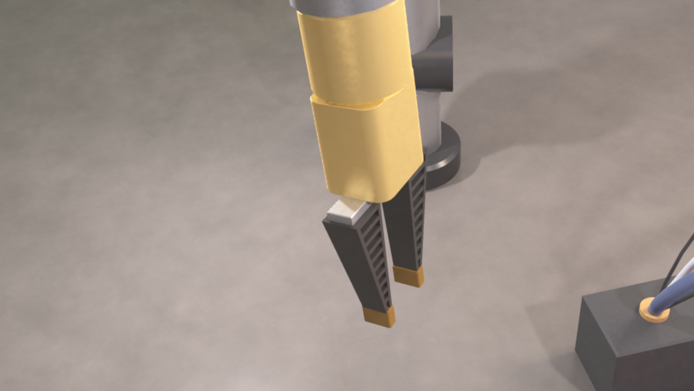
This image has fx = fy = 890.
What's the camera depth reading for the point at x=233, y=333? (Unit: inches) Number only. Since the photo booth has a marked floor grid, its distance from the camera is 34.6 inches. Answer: 34.6
